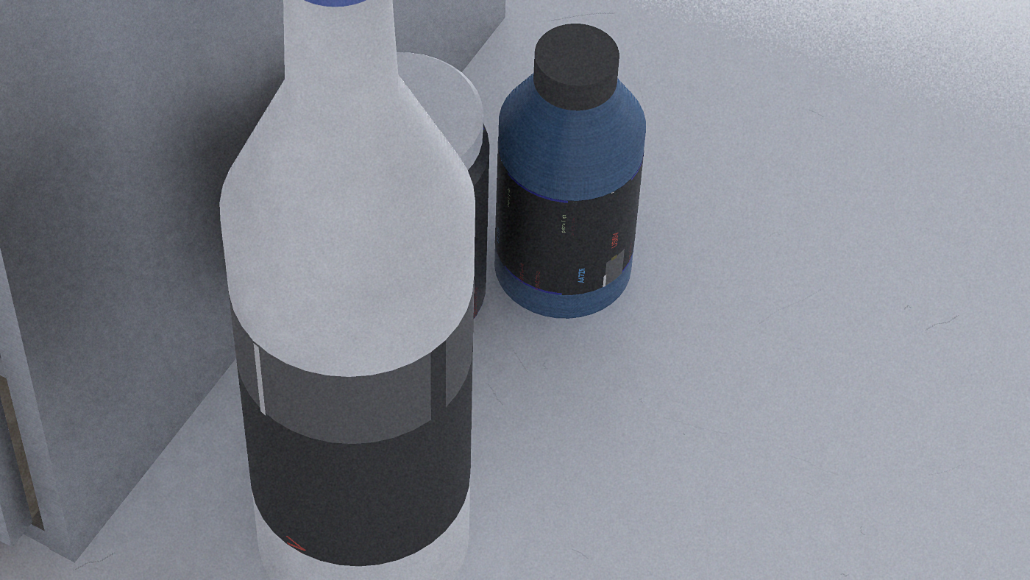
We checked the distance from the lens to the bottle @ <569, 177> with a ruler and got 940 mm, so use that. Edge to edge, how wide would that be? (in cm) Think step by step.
Depth = 94.0 cm (your figure)
Edges: (497, 167), (640, 174)
Size in pixels = √((640 − 497)² + (174 − 167)²) = 143 px
Focal length ≈ 2360 px
Physical size = depth × size in pixels ÷ focal length = 94.0 × 143 ÷ 2360 = 5.7 cm
